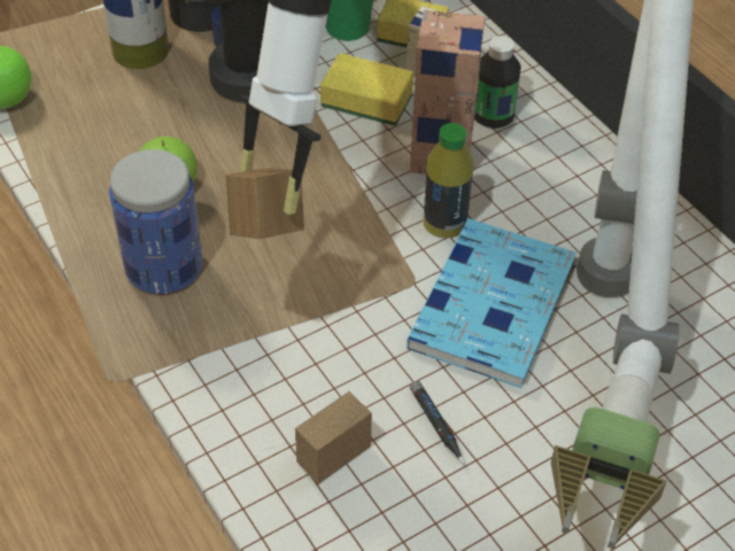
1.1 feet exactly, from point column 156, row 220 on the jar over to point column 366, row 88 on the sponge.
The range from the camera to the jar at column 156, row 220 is 3.8 feet.
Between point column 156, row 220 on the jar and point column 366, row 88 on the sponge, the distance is 1.1 feet.
